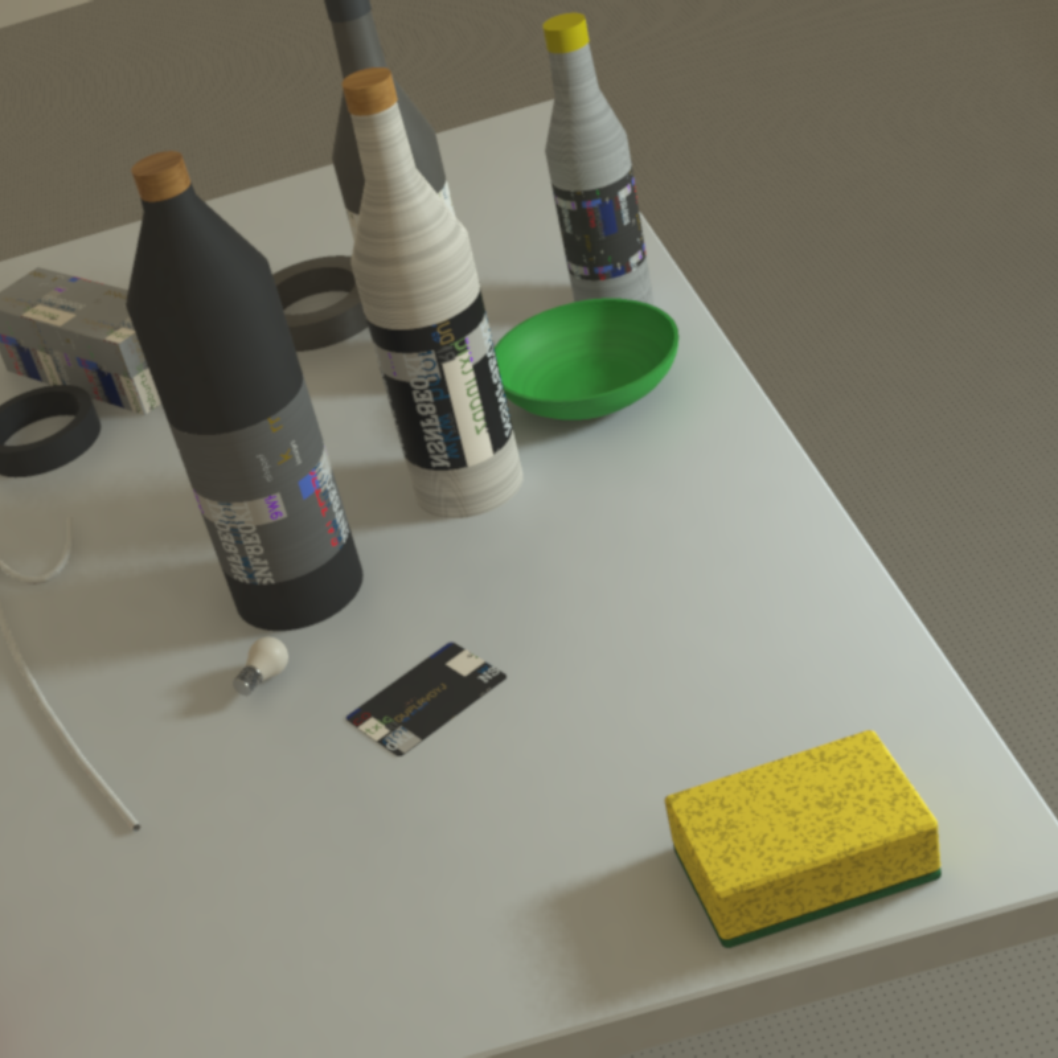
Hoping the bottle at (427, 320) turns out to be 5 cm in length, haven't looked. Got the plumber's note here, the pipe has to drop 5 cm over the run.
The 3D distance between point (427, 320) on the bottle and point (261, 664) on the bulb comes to 24 cm.
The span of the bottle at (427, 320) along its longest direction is 31 cm.
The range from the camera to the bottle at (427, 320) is 108 cm.
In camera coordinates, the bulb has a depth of 107 cm.
